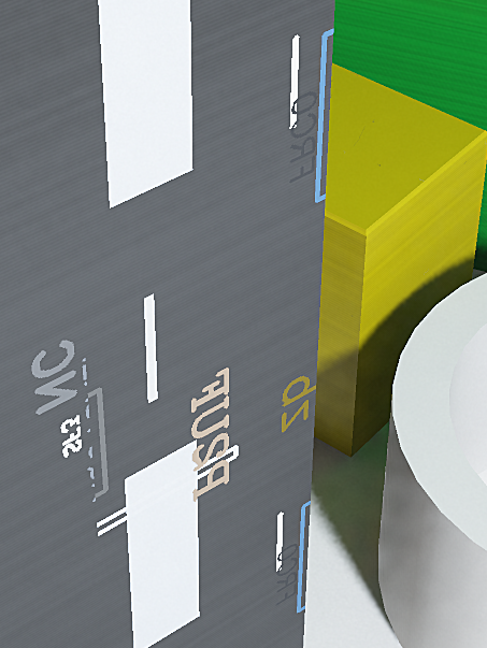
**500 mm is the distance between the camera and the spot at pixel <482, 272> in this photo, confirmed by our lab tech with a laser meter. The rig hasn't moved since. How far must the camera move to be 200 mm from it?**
300 mm

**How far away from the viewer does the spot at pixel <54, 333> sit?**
263 mm

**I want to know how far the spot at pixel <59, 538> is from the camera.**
292 mm

